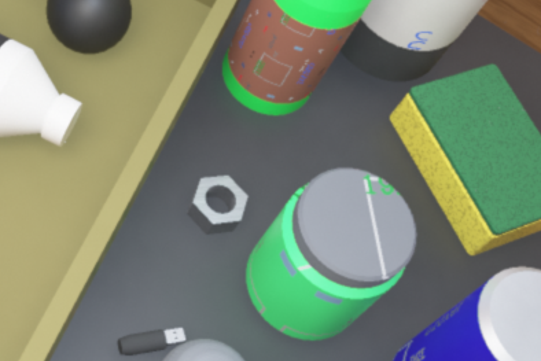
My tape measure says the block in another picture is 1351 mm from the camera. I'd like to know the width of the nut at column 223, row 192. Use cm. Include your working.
Distance ≈ 65.1 cm
Edges: (192, 196), (242, 213)
Apparent span = √((242 - 192)² + (213 - 196)²) = 53 px
Focal length ≈ 1030 px
True span = distance · apparent span / focal length = 65.1 · 53 / 1030 = 3.3 cm
